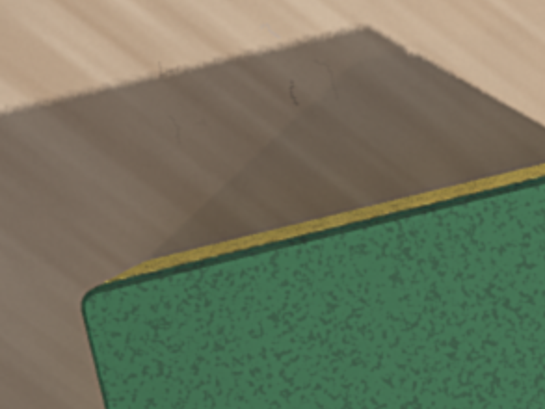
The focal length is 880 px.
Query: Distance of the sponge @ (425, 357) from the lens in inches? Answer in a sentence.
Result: The z-distance from the camera to the sponge @ (425, 357) is 5.5 inches.
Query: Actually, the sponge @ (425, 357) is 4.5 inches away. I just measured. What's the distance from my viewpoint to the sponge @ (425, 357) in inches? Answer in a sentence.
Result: The scene depth at the sponge @ (425, 357) is 4.5 inches.
